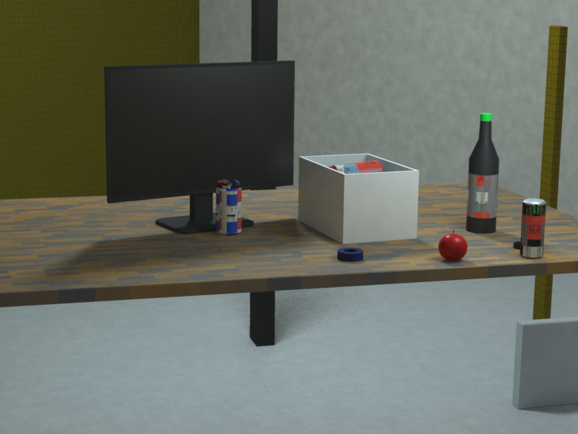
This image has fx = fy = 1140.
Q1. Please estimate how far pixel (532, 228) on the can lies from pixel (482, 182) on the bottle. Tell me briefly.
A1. Close to 0.29 metres.

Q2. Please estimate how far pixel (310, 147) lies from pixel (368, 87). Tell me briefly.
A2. Somewhere around 0.58 metres.

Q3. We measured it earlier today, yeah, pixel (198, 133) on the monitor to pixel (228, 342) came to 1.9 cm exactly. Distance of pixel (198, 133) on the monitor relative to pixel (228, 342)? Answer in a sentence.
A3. Roughly 1.94 metres. The 1.9 cm figure must have the wrong number or unit.

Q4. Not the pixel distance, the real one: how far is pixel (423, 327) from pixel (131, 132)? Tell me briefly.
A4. Looks like 2.44 metres.

